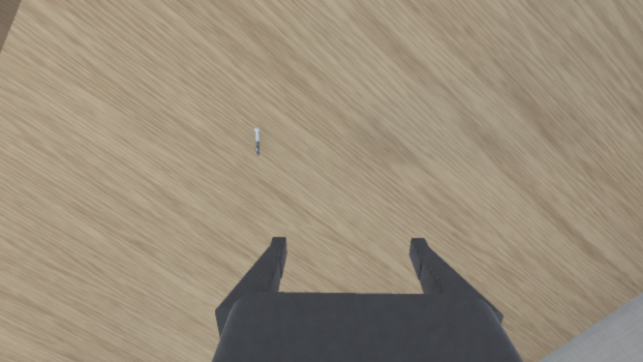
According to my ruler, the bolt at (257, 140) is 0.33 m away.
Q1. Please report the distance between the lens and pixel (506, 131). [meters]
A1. 0.329 m

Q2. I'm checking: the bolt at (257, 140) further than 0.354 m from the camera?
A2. no

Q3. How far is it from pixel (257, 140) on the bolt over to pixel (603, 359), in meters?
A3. 0.51 m

